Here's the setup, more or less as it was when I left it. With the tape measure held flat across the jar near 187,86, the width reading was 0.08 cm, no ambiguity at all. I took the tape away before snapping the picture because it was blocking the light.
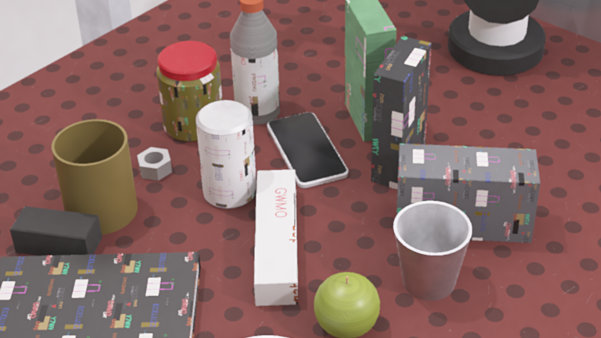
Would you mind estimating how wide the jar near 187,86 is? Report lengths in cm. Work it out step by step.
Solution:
0.08 cm can't be right, so I'll go by the picture.
Depth ≈ 134.4 cm
Opposite edges: (160, 93), (221, 88)
Apparent size = √((221 - 160)² + (93 - 88)²) = 61 px
Focal length ≈ 1040 px
Real size = depth · apparent size / focal length = 134.4 · 61 / 1040 = 7.9 cm
